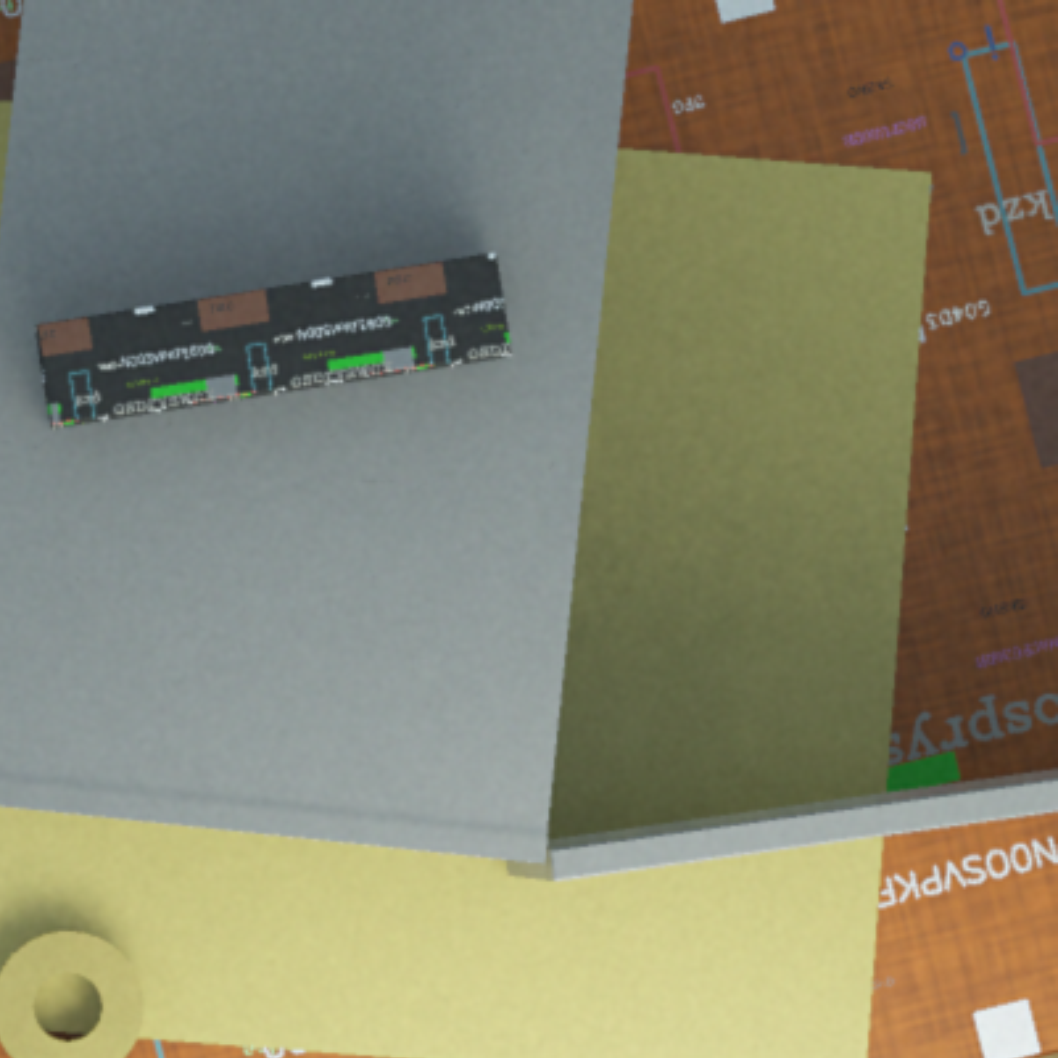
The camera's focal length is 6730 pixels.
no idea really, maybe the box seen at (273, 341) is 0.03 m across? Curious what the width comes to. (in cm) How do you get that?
Distance from the camera ~ 286.1 cm
Edges: (265, 288), (281, 392)
Size in the image = sqrt((281 - 265)**2 + (392 - 288)**2) = 105 px
Actual size = distance from the camera * size in the image / focal length = 286.1 * 105 / 6730 = 4.5 cm
